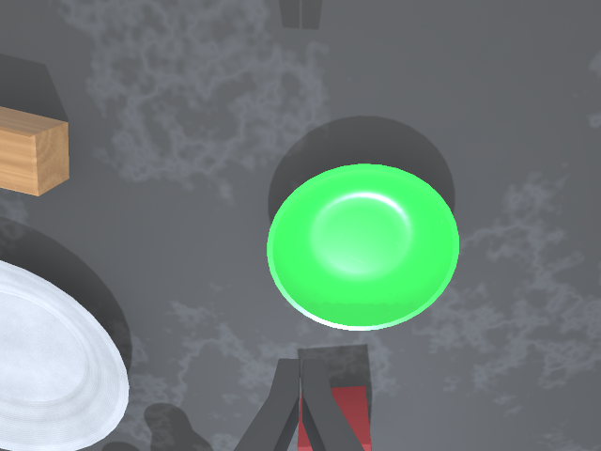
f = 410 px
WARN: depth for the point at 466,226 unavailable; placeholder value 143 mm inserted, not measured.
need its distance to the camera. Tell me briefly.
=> Around 233 mm.
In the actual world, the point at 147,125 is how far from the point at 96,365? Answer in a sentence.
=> The distance is about 174 mm.
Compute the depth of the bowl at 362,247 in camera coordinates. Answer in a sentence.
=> Its depth is about 238 mm.
